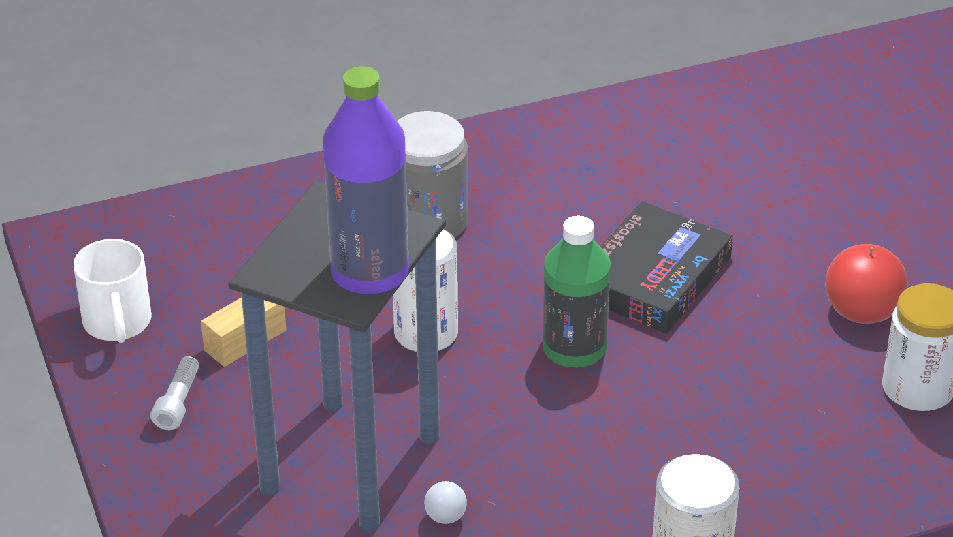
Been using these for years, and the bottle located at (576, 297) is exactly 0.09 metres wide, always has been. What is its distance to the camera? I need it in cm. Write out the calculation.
Physical size ≈ 9.0 cm (from the question)
Opposite edges: (543, 290), (608, 292)
Size in the image = √((608 - 543)² + (292 - 290)²) = 65 px
Focal length ≈ 2230 px
Distance = focal length × physical size / size in the image = 2230 × 9.0 / 65 = 308.8 cm
